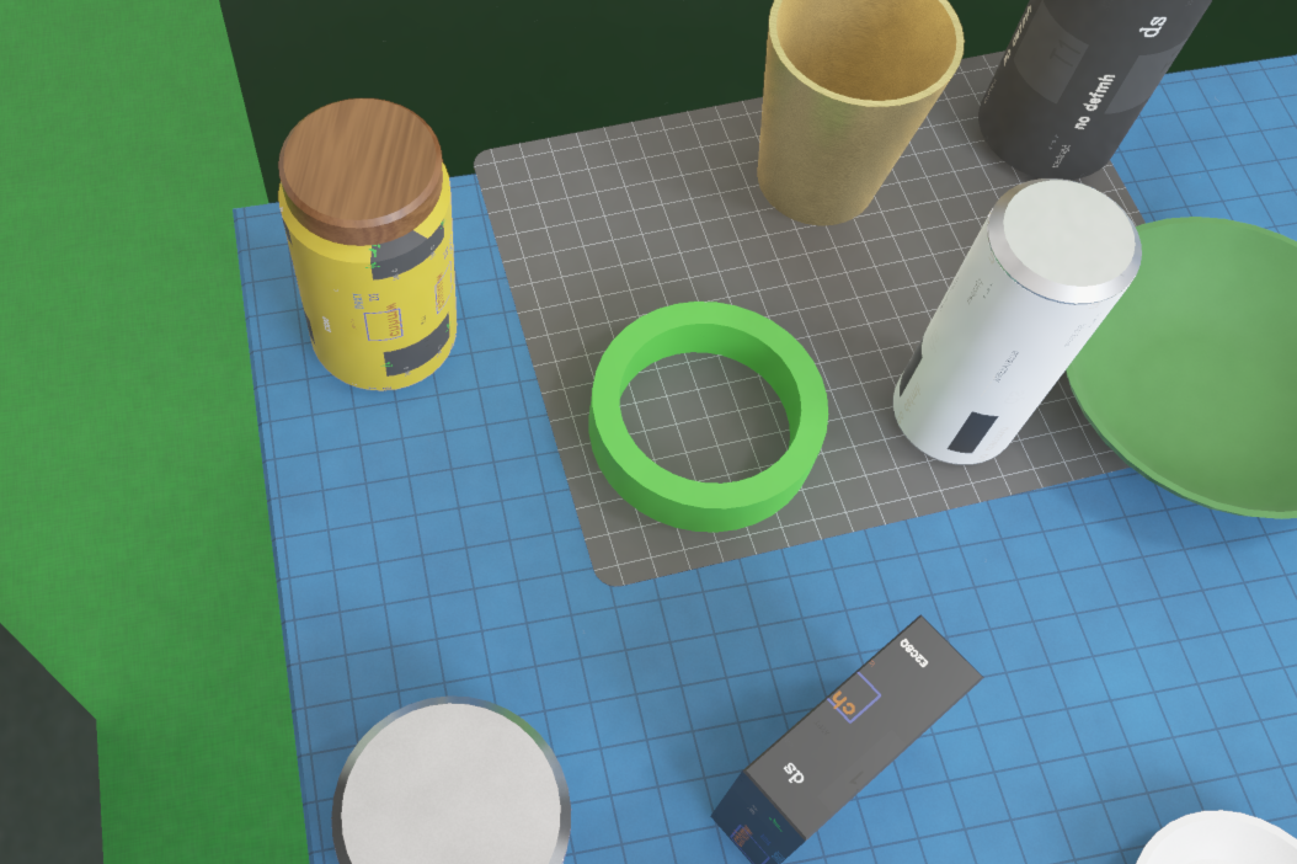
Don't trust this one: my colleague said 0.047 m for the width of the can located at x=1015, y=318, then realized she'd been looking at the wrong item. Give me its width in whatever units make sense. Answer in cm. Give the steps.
Distance ≈ 49.3 cm
Edge pixels: (954, 279), (1068, 364)
Size in pixels = √((1068 − 954)² + (364 − 279)²) = 142 px
Focal length ≈ 1340 px
Real size = distance × size in pixels ÷ focal length = 49.3 × 142 ÷ 1340 = 5.2 cm
